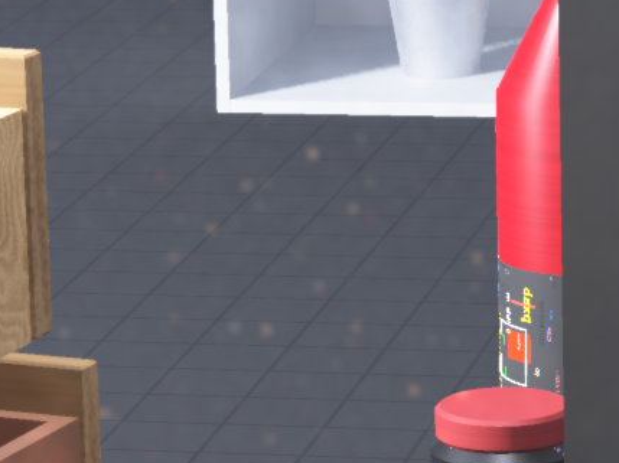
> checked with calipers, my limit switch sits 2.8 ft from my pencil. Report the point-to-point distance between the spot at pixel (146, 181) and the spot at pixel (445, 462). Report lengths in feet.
3.4 ft
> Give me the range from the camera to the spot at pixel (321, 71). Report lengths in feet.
10.8 ft
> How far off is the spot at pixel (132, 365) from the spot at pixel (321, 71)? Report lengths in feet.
2.7 ft
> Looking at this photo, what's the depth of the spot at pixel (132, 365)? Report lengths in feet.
8.3 ft
